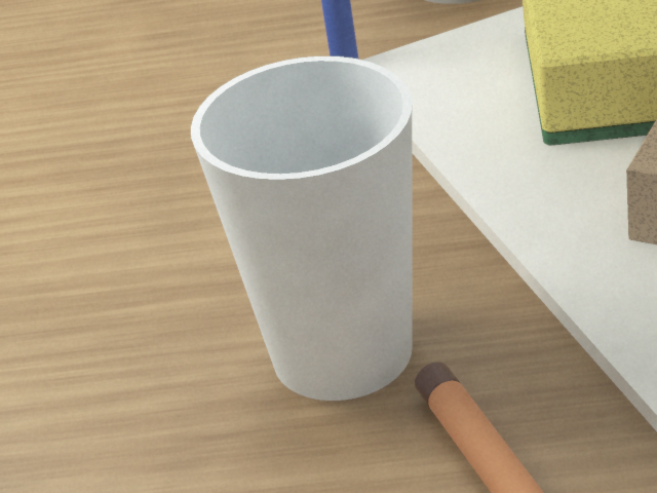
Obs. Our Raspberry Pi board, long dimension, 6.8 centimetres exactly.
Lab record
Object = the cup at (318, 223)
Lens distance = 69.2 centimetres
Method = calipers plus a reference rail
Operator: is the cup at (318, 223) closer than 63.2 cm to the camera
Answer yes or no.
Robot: No.
